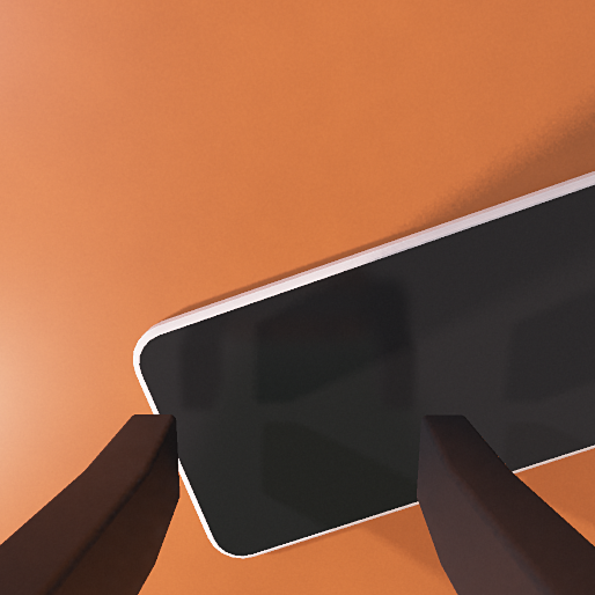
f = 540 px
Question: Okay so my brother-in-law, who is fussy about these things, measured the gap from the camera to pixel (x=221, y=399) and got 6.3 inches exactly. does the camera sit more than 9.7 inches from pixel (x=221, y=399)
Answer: Nope

